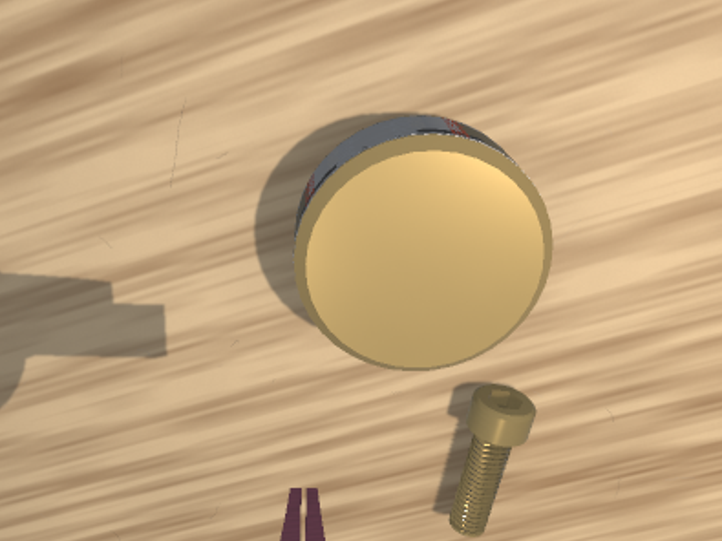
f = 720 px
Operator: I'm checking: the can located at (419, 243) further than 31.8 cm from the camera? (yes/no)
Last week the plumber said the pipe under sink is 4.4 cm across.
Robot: no
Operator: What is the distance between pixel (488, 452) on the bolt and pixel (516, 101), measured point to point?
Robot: 13.5 cm
